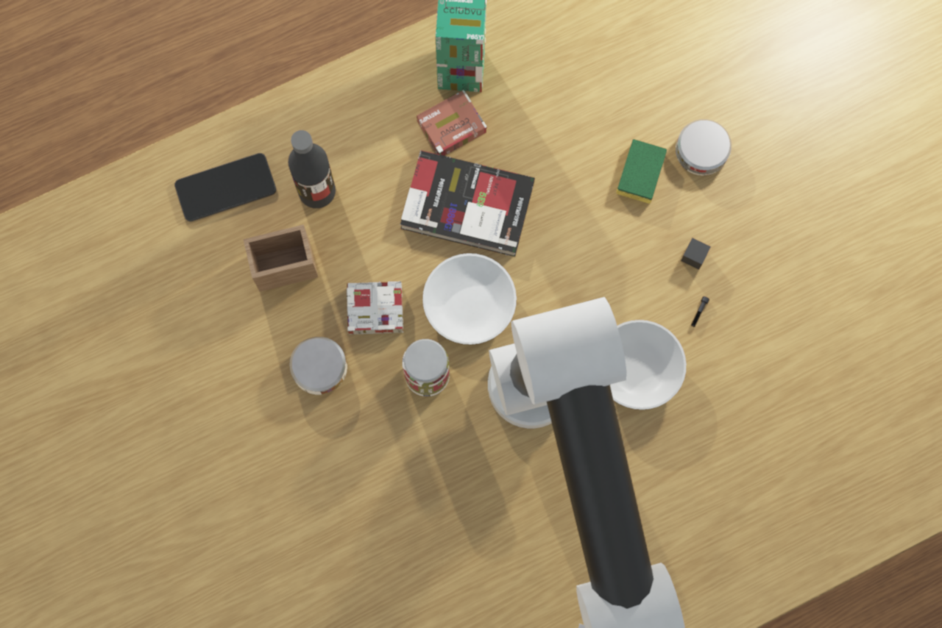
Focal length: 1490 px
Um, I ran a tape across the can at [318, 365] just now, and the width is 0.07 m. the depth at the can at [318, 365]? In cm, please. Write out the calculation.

Actual span = 7.0 cm (from the question)
Opposite edges: (294, 377), (343, 353)
Apparent span = √((343 − 294)² + (377 − 353)²) = 55 px
Distance from the camera = focal length × actual span / apparent span = 1490 × 7.0 / 55 = 189.6 cm
